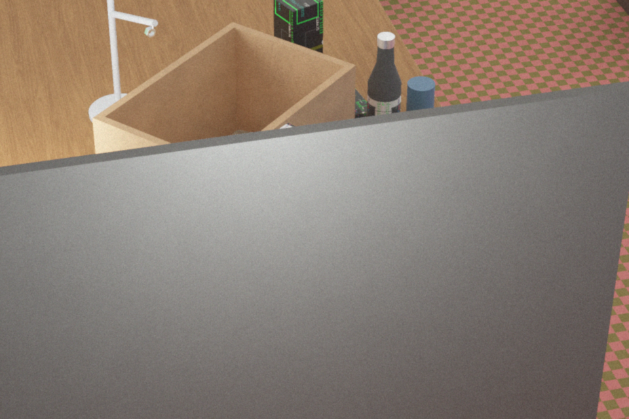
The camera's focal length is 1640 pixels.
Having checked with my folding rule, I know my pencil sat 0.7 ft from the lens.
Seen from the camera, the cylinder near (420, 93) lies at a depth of 9.9 ft.
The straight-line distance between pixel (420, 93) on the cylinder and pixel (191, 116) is 1.4 ft.
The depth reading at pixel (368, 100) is 9.6 ft.
